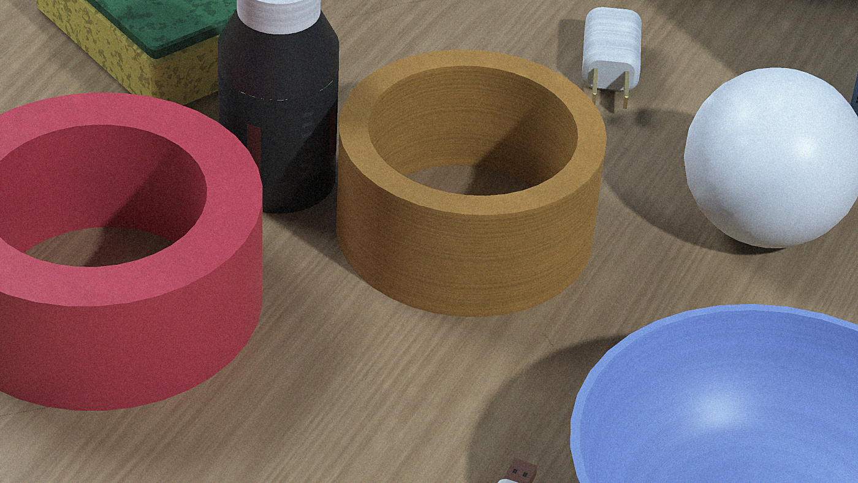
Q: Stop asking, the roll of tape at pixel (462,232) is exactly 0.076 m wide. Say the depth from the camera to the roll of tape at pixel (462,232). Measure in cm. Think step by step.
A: Real size ≈ 7.6 cm (your figure)
Edge pixels: (337, 179), (599, 187)
Size in pixels = sqrt((599 - 337)^2 + (187 - 179)^2) = 262 px
Focal length ≈ 2050 px
Depth = focal length * real size / size in pixels = 2050 * 7.6 / 262 = 59.5 cm
